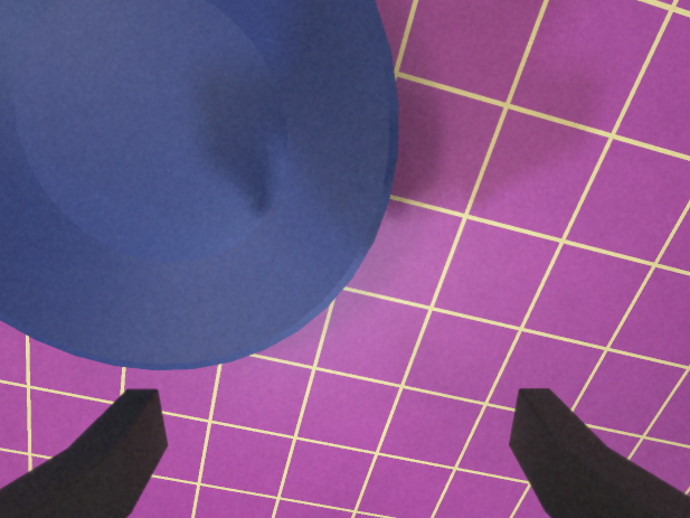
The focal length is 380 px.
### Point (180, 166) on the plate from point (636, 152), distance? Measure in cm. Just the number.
17.4

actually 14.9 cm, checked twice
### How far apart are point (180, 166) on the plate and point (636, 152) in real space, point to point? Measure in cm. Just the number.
14.9

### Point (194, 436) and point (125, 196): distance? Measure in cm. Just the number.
10.5

